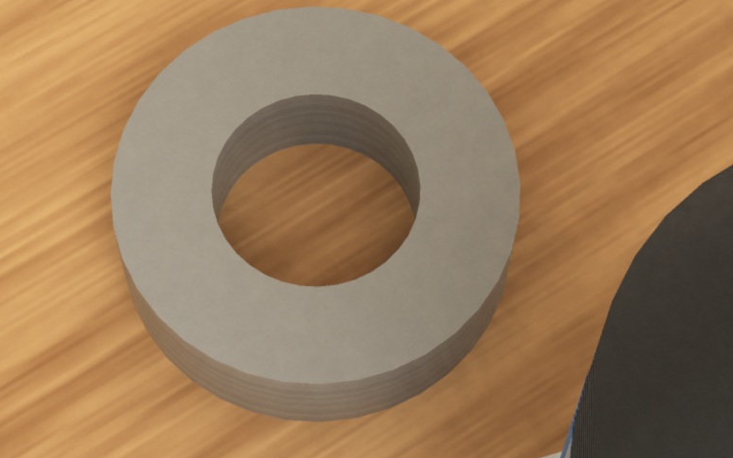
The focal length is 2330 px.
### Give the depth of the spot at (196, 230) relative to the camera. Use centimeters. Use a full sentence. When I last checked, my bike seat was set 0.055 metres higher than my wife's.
The z-distance from the camera to the spot at (196, 230) is 35.3 centimeters.

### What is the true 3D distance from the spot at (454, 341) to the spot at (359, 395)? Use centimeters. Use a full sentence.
Measured in 3D, the distance from the spot at (454, 341) to the spot at (359, 395) is 1.7 centimeters.

